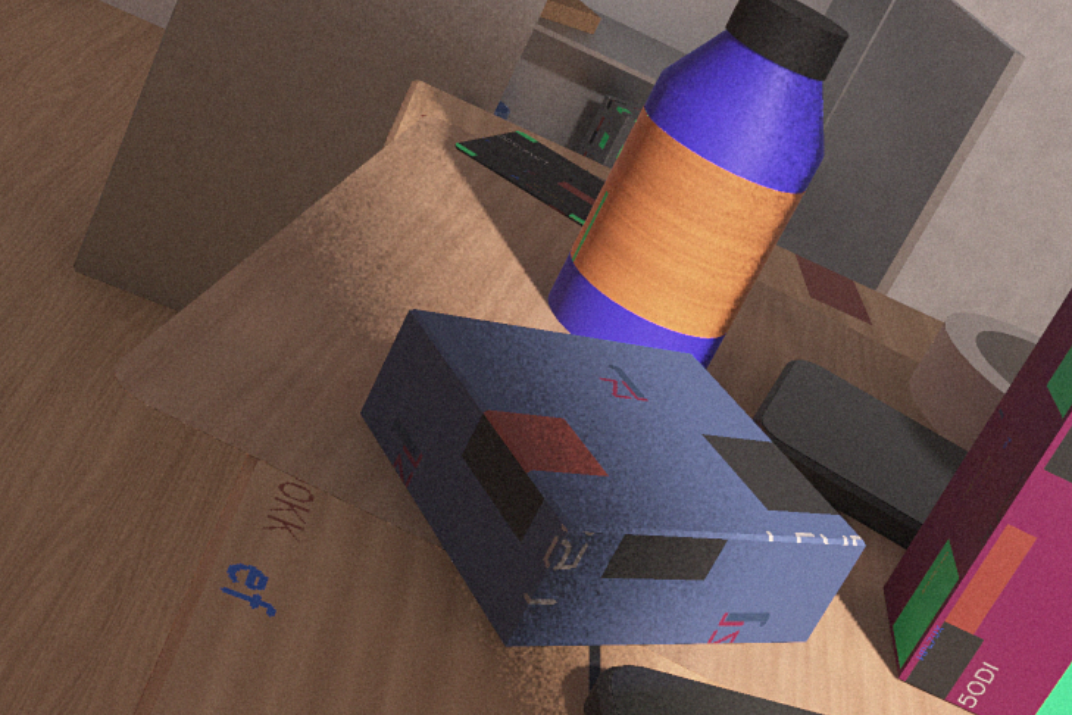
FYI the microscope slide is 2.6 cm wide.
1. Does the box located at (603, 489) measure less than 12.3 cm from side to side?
Yep
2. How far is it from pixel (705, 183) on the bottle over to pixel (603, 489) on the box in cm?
12.8 cm
